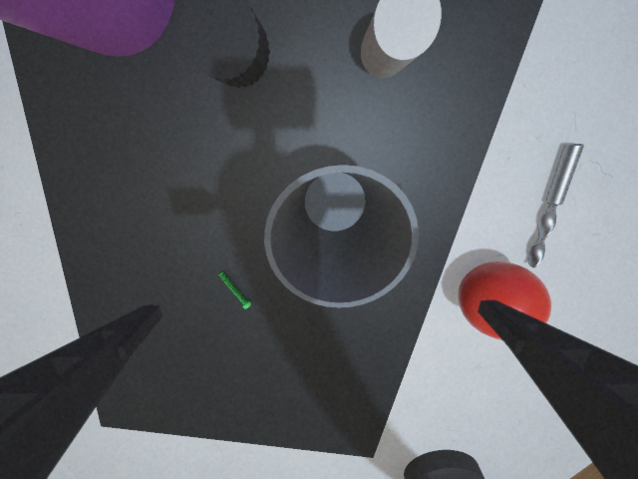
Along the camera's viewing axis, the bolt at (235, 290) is 0.23 m out.
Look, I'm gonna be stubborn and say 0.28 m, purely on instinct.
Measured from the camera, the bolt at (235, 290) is 0.23 m away.
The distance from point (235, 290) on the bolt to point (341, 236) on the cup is 0.1 m.
